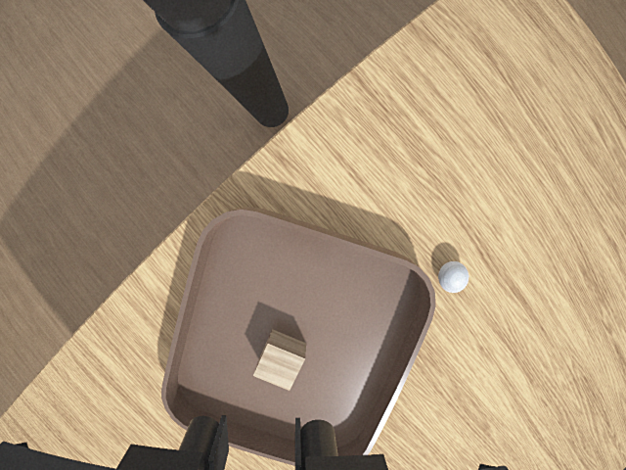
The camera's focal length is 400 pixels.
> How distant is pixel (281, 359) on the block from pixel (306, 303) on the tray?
Roughly 62 mm.
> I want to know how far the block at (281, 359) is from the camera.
Roughly 358 mm.
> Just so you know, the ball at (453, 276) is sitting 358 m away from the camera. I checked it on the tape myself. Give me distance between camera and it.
About 358 mm, going by the photo. Is 358 m a typo?
